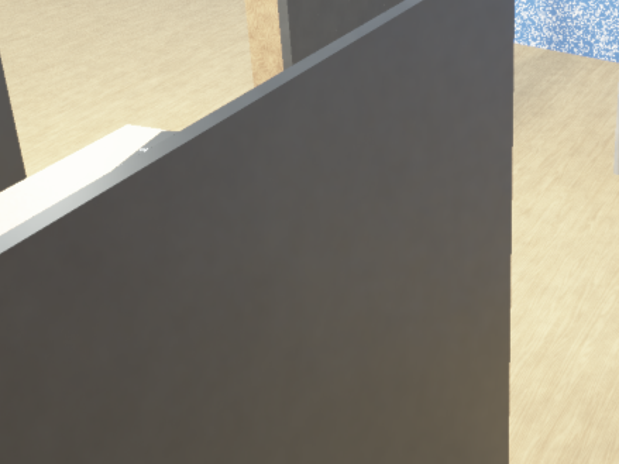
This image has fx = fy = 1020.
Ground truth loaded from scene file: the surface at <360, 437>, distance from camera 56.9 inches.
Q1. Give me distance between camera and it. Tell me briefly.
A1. Using the given value, 56.9 inches.

